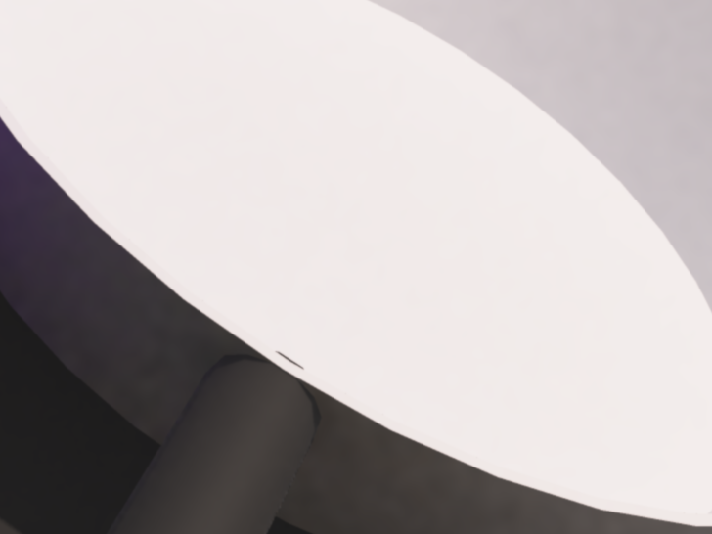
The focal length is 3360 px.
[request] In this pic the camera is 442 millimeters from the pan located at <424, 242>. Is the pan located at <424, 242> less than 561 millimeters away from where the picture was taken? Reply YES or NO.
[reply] YES
